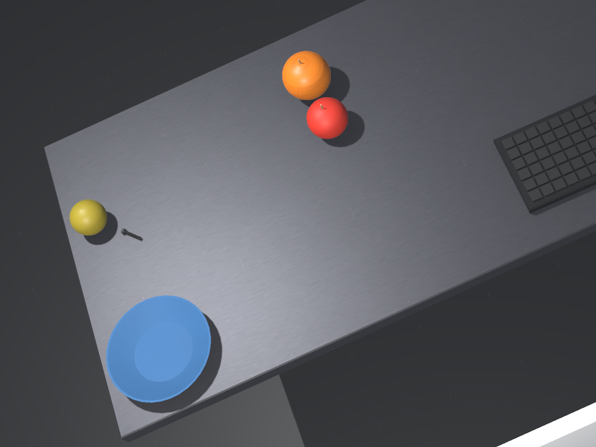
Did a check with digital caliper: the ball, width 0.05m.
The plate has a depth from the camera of 1.32m.
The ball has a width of 0.05m.
